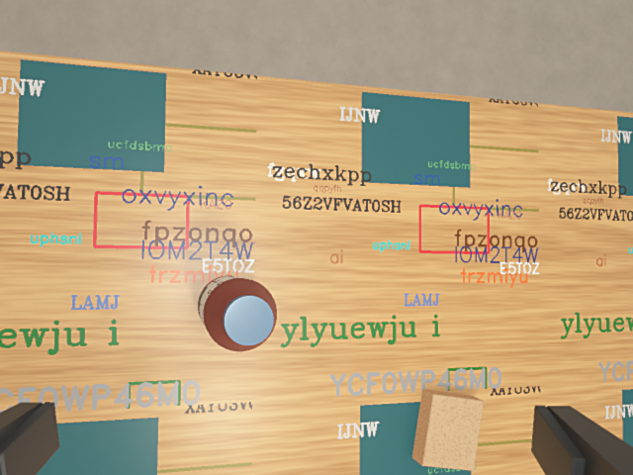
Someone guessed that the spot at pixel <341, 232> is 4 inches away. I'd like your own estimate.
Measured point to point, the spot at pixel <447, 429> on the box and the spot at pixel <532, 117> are 12 inches apart.
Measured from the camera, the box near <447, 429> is 19 inches away.
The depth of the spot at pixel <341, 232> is 19 inches.
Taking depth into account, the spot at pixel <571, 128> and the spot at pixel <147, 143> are 16 inches apart.
